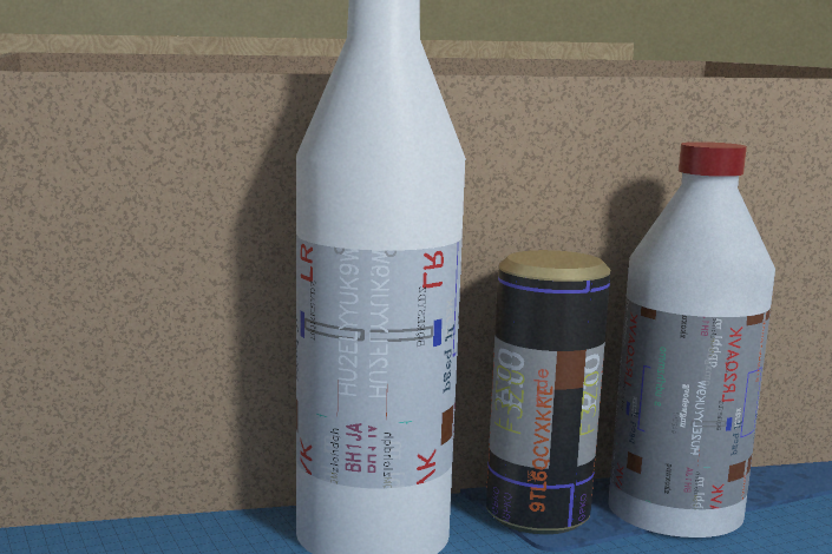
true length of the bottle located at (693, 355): 7.5 in
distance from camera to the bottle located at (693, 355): 20.4 in
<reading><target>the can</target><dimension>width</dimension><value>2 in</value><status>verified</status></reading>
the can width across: 2 in
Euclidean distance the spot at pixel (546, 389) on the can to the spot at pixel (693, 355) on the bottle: 2.8 in
